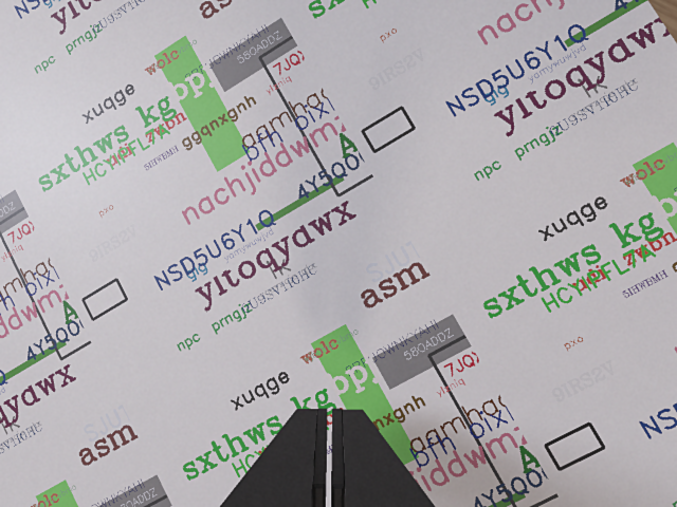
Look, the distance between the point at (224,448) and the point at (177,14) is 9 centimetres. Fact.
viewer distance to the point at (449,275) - 10 centimetres
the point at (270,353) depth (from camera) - 10 centimetres
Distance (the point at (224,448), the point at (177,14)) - 9 centimetres
